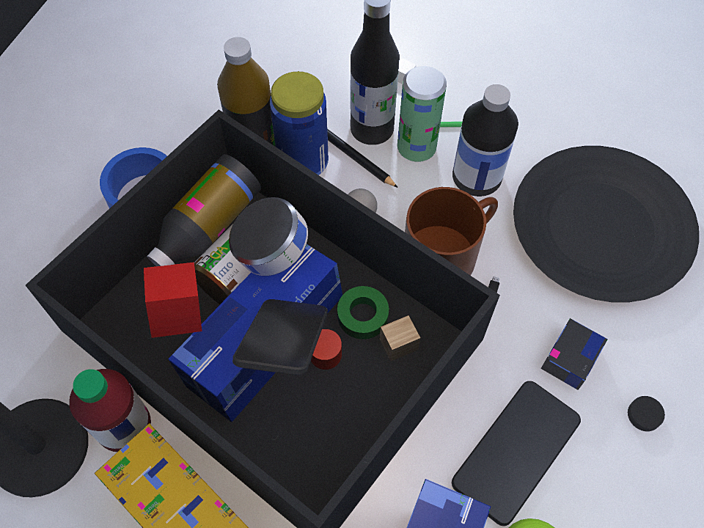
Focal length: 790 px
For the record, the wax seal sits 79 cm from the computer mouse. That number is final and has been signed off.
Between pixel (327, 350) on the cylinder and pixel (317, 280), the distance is 8.1 cm.
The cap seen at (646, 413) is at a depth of 88.2 cm.
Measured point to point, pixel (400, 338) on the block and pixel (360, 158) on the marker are 27.3 cm apart.
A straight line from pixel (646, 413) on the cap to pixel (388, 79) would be 49 cm long.
